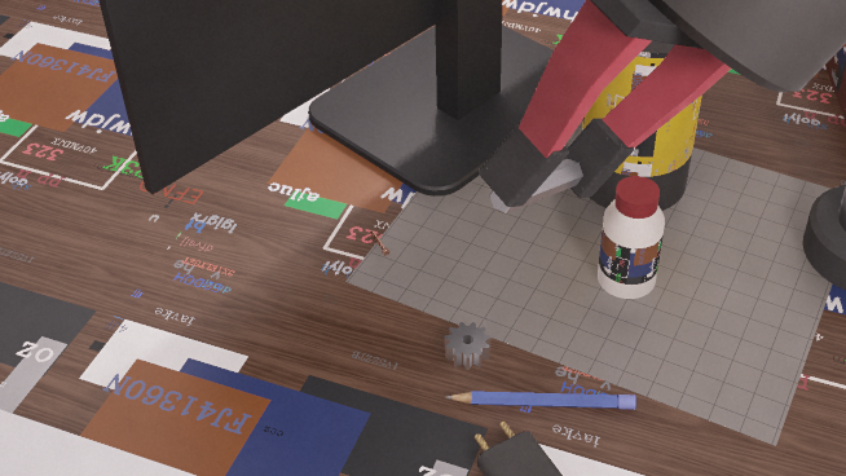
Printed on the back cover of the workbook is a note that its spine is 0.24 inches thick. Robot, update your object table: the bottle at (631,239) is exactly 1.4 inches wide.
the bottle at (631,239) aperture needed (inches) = 1.4
